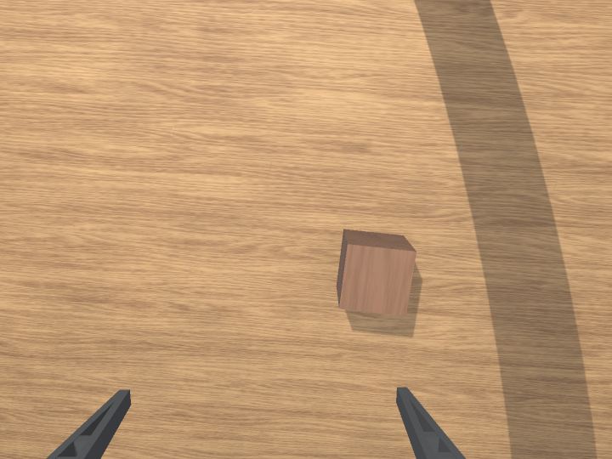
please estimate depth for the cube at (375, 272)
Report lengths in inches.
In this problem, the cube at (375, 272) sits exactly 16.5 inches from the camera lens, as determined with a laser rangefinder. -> 16.5 inches
